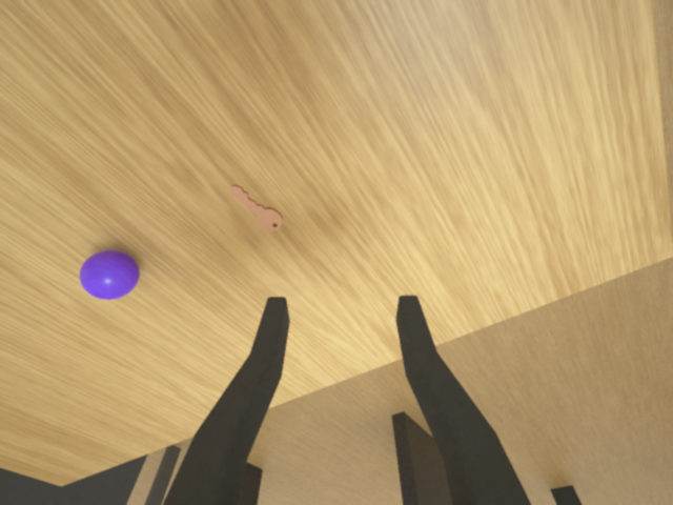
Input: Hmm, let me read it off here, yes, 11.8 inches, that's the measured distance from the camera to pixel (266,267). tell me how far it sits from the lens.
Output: The camera is 11.8 inches from pixel (266,267).
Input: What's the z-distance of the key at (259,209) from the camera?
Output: It's 10.2 inches away.
